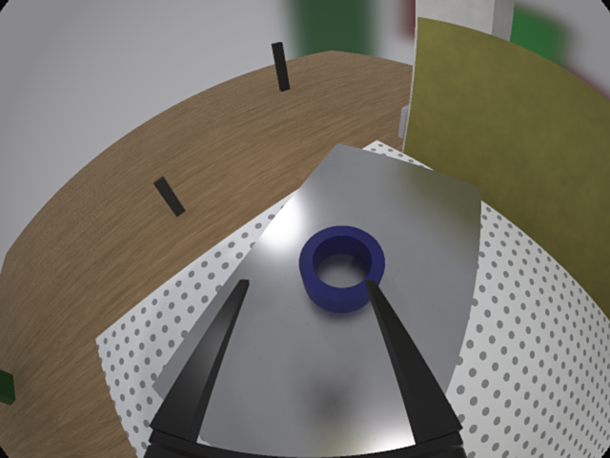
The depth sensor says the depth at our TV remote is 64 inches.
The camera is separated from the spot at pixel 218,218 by 56 inches.
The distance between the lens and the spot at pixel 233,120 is 93 inches.
